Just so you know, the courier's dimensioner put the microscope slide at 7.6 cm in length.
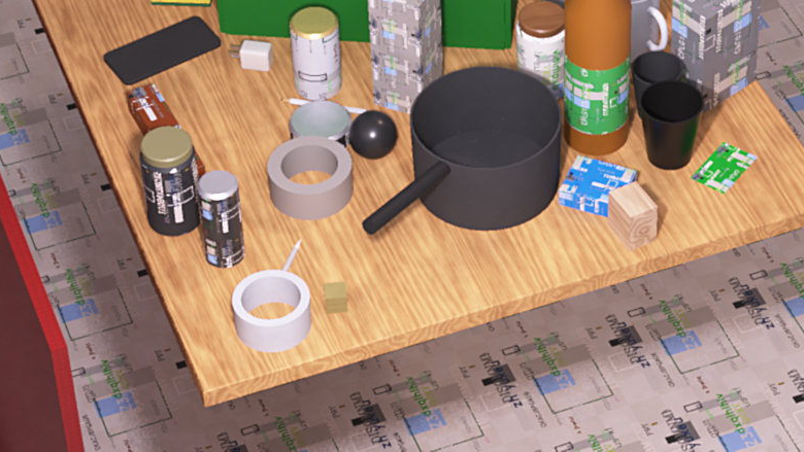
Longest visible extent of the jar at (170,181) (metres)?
0.15 m
